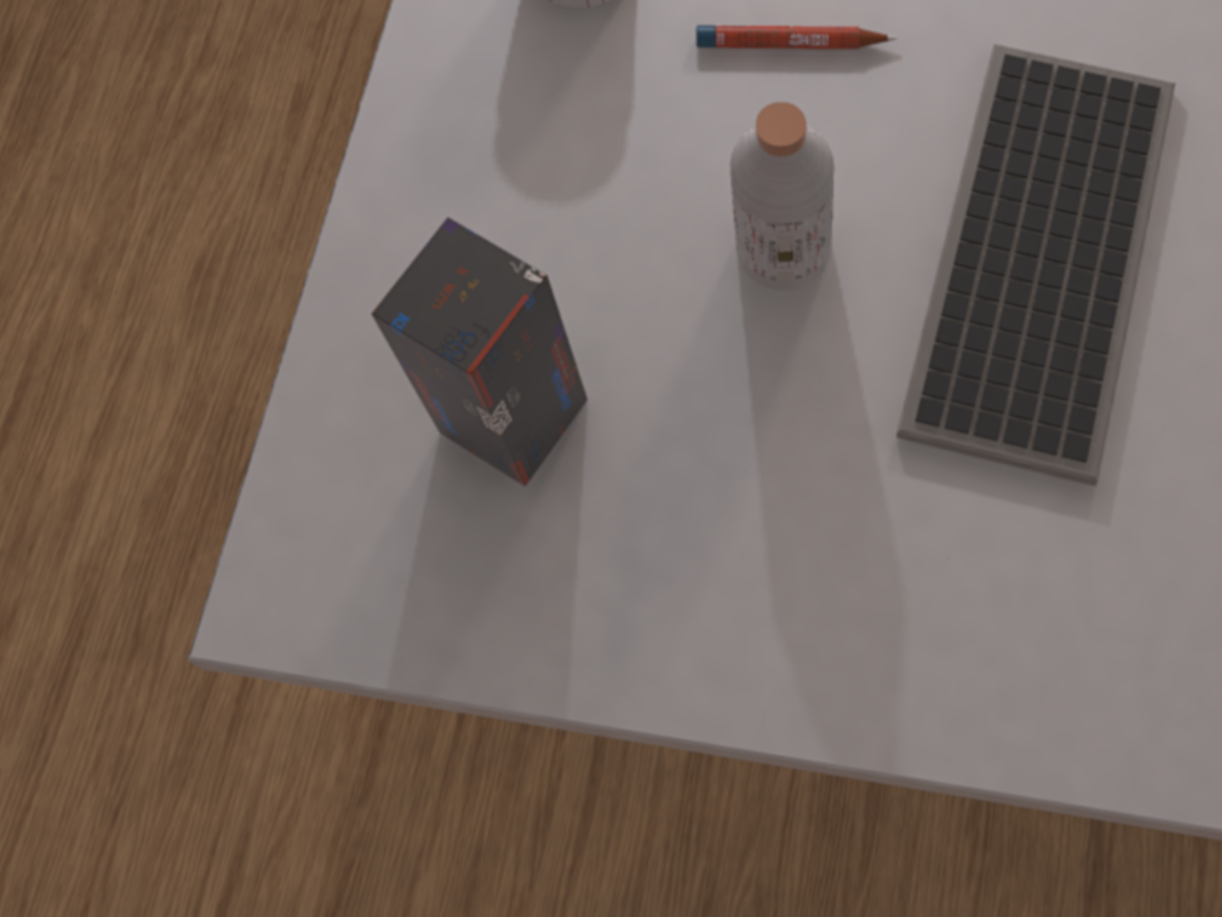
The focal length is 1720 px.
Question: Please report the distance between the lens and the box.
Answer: about 36.4 in

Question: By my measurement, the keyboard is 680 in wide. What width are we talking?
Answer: It looks closer to 5.1 in, so I'd double-check that 680 in.

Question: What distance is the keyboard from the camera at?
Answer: about 45 in

